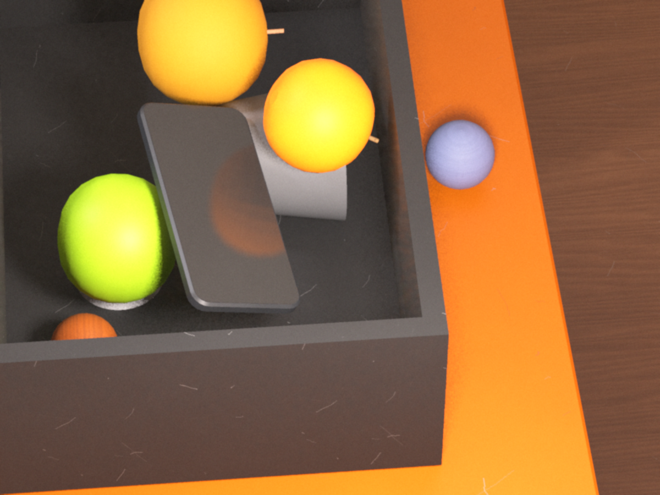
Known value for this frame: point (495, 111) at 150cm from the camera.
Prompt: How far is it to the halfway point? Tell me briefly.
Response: Going by the figure you gave, it's 75cm.

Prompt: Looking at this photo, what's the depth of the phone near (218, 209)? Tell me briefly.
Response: The z-distance from the camera to the phone near (218, 209) is 136cm.

